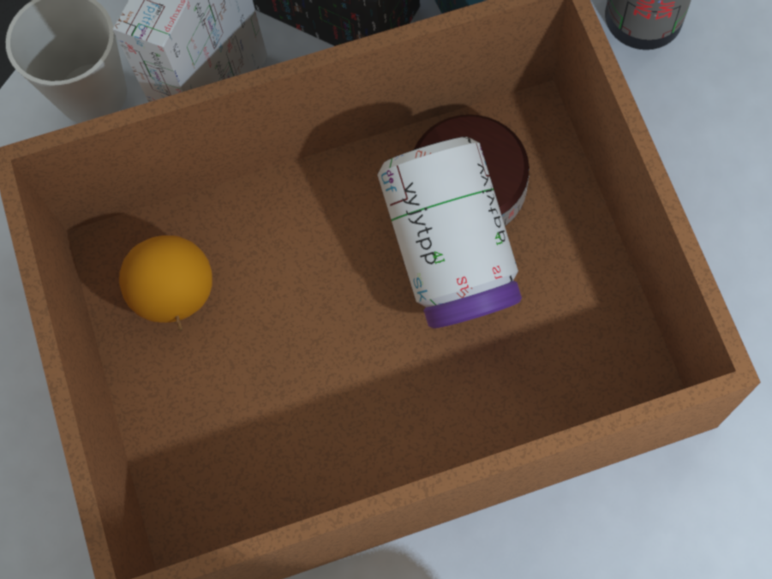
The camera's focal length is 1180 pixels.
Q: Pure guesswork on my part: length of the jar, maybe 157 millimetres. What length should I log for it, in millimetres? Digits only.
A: 113
